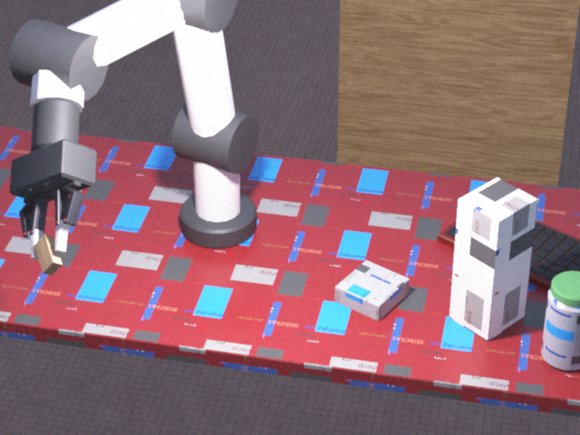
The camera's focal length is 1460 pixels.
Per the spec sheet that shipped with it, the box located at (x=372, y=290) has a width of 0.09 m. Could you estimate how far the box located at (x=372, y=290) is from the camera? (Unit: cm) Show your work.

Actual span = 9.0 cm (given)
Edge pixels: (345, 277), (398, 302)
Apparent span = √((398 − 345)² + (302 − 277)²) = 59 px
Distance from the camera = focal length × actual span / apparent span = 1460 × 9.0 / 59 = 222.7 cm
